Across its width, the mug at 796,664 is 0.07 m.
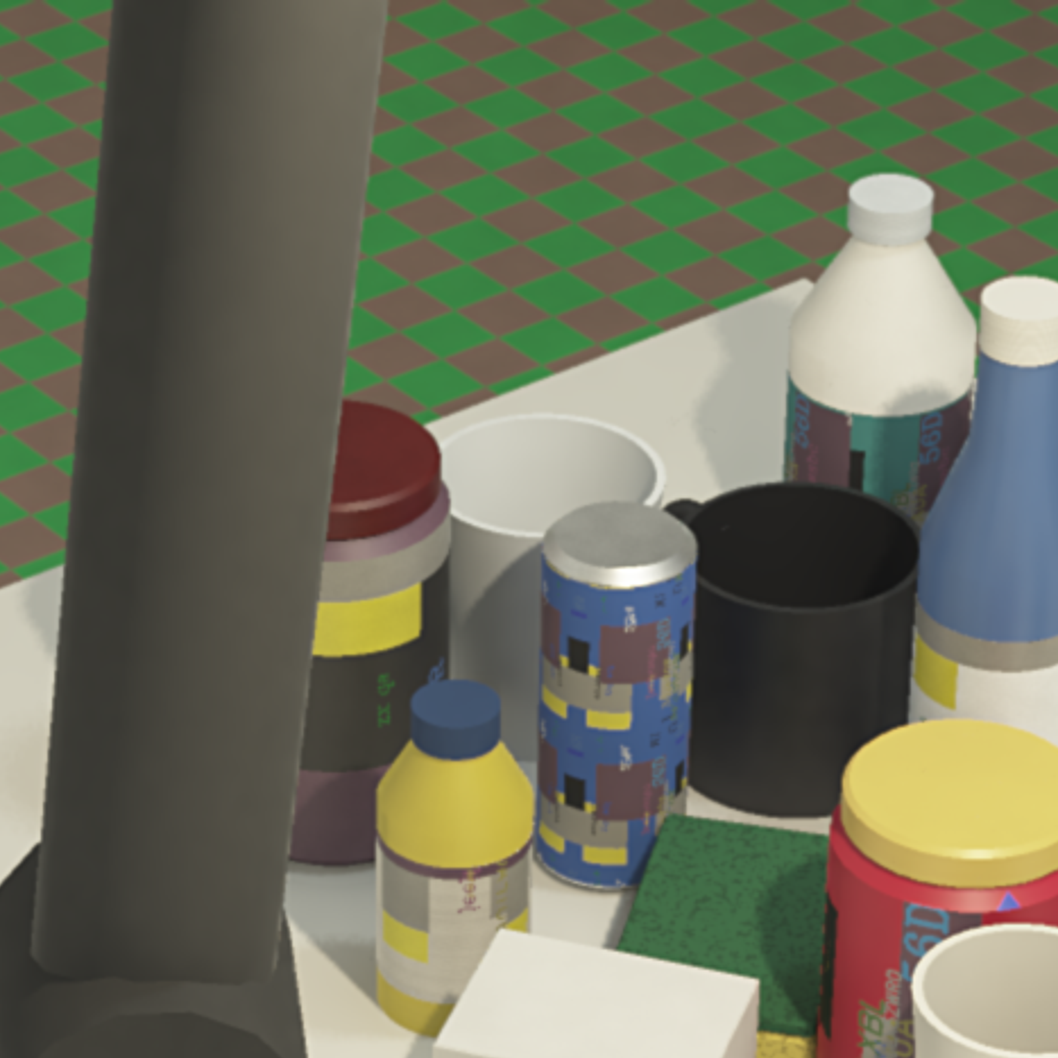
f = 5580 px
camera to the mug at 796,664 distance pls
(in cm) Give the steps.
Actual size: about 7.0 cm (your figure)
Endpoints: (694, 659), (911, 640)
Size in the image = sqrt((911 - 694)^2 + (659 - 640)^2) = 218 px
Distance = focal length * actual size / size in the image = 5580 * 7.0 / 218 = 179.2 cm
